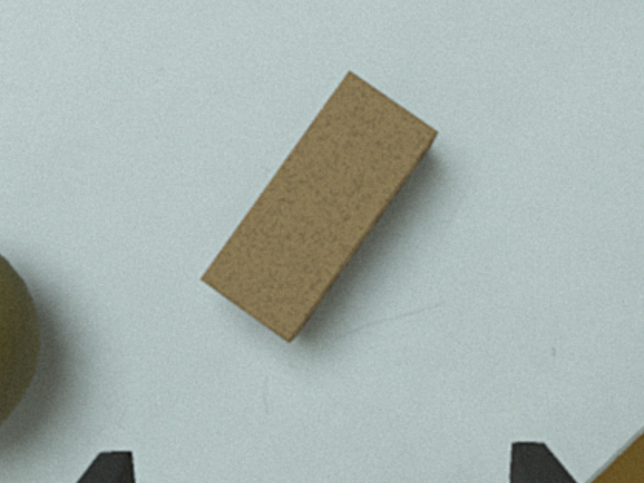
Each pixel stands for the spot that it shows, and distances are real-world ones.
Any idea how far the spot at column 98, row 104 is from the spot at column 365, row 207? ~0.097 m
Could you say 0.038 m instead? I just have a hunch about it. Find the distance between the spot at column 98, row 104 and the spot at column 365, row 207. ~0.097 m
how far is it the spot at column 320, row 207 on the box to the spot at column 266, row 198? ~0.015 m
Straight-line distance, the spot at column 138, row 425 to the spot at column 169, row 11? ~0.131 m
